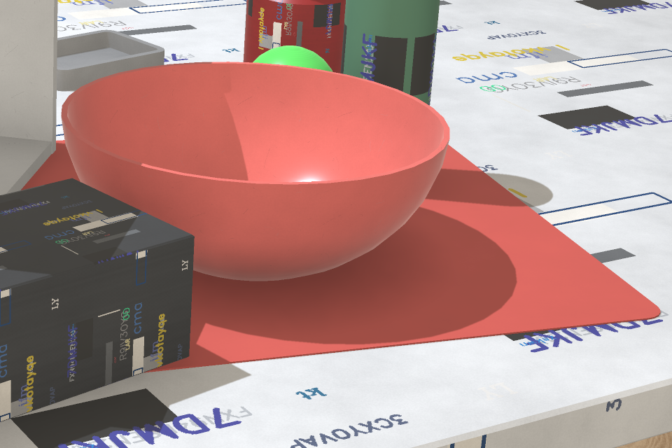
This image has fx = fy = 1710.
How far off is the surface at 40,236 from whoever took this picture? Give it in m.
0.736 m, roughly.

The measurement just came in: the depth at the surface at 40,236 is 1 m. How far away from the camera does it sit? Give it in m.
It's 1 m away.

